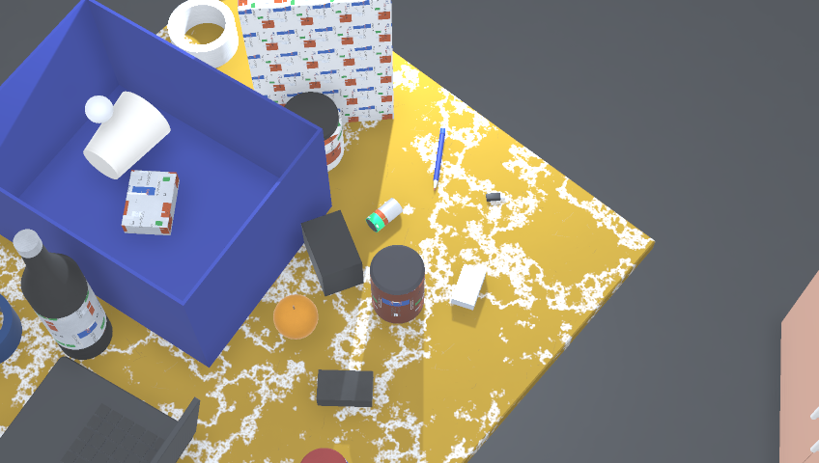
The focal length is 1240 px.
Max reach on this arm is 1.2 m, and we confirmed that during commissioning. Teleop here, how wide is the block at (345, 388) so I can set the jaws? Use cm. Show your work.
Depth ≈ 167.4 cm
Edges: (344, 405), (345, 370)
Apparent span = √((345 - 344)² + (405 - 370)²) = 35 px
Actual span = depth · apparent span / focal length = 167.4 · 35 / 1240 = 4.7 cm
